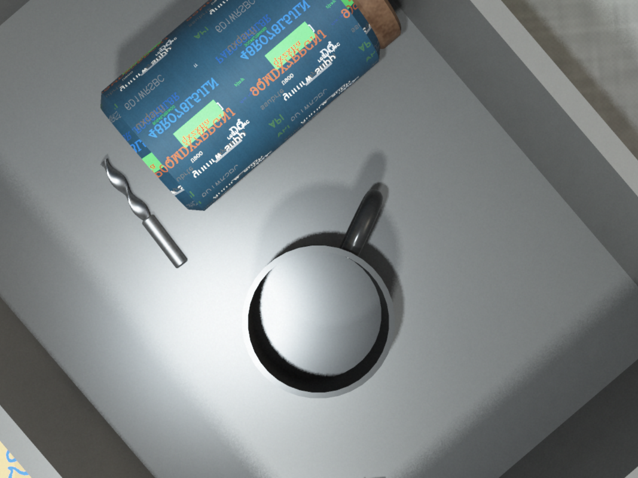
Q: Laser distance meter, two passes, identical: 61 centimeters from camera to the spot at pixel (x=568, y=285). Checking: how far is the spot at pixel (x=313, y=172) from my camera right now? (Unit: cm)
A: 60.9
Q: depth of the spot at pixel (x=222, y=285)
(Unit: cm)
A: 60.8
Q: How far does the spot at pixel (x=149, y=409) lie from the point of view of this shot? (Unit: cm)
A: 60.8
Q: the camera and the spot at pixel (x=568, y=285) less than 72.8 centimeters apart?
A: Yes
